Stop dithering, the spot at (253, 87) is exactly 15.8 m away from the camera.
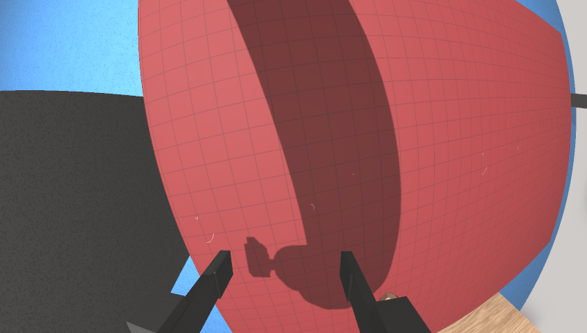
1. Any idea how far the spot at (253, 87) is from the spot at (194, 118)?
approx. 5.3cm
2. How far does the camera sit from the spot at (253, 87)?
Roughly 15.8cm. The 15.8 m figure must have the wrong number or unit.
